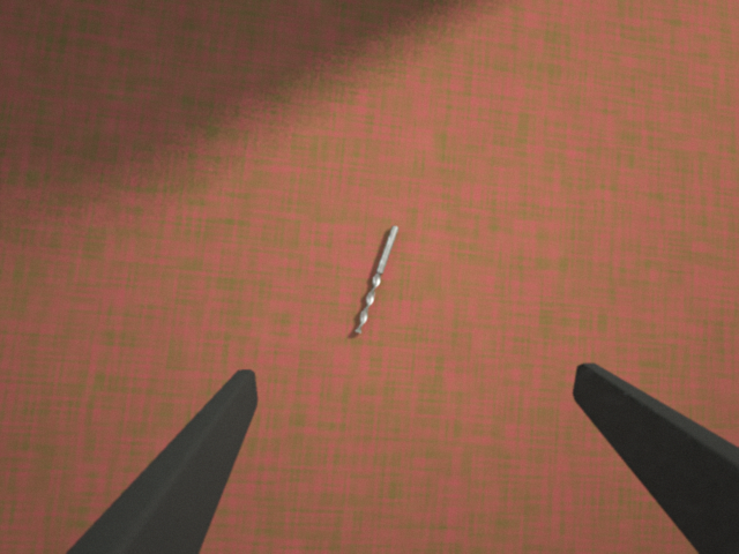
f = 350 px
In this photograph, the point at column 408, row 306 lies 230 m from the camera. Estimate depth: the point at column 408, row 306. 230 m can't be right. It looks like about 231 millimeters.
